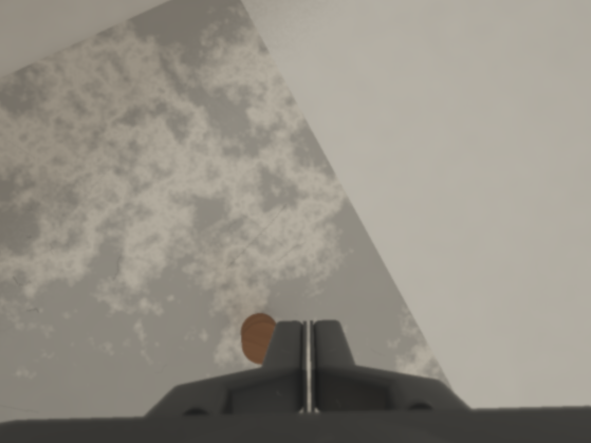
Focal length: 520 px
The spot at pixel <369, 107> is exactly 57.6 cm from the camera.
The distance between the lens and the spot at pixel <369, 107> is 57.6 cm.
